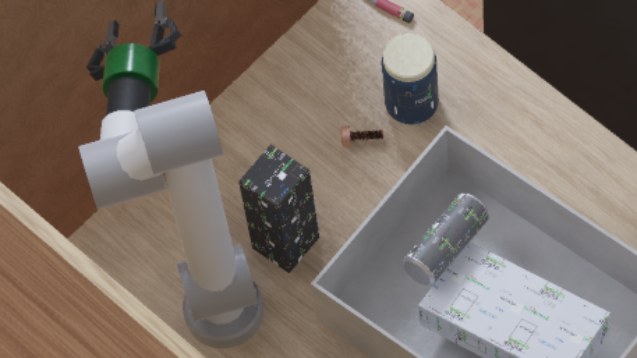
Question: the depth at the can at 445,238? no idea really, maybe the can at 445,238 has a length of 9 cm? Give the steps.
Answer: Actual span ≈ 14.2 cm
Opposite edges: (412, 278), (479, 200)
Apparent span = √((479 - 412)² + (278 - 200)²) = 103 px
Focal length ≈ 2670 px
Depth = focal length · actual span / apparent span = 2670 · 14.2 / 103 = 368.1 cm
